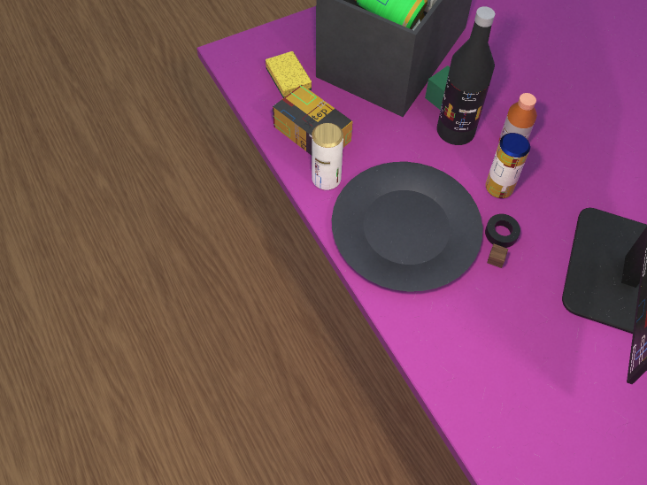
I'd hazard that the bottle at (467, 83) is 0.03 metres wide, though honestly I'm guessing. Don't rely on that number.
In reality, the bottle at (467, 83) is 0.07 metres wide.
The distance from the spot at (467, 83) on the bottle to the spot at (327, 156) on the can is 0.27 metres.
